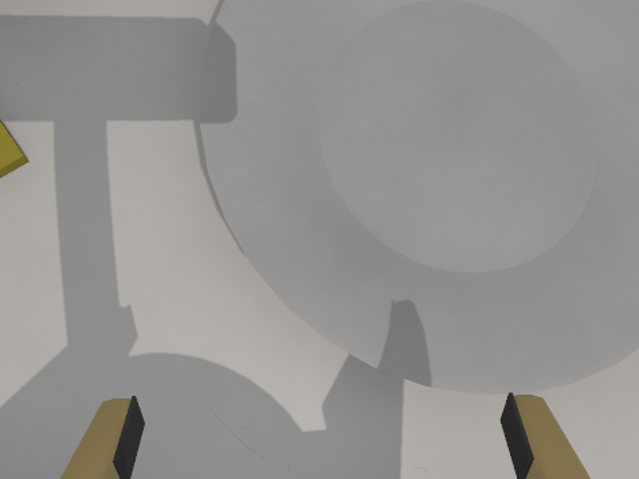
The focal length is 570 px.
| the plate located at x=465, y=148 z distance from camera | 8 inches |
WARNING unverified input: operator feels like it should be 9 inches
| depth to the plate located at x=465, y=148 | 8 inches |
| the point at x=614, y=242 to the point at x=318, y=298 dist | 4 inches |
